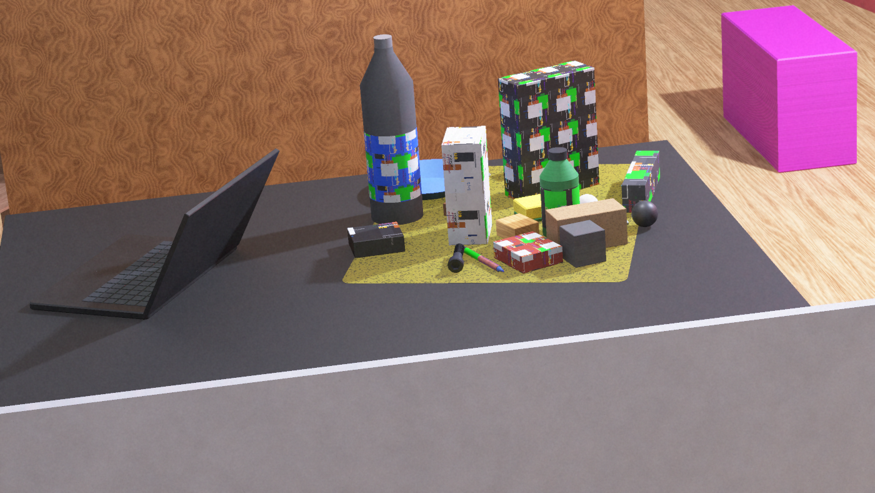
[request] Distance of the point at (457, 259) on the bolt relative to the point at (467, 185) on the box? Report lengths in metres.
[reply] It comes to 0.15m.
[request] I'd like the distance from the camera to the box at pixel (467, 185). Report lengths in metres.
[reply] The depth is 3.22m.
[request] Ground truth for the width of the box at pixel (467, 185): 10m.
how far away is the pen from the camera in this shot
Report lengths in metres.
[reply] Looks like 3.17m.
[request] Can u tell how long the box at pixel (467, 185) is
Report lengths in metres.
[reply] It measures roughly 0.19m.
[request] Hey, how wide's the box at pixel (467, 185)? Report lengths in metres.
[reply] Roughly 0.07m. The 10m figure must have the wrong number or unit.
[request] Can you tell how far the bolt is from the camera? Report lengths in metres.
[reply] Maybe 3.13m.
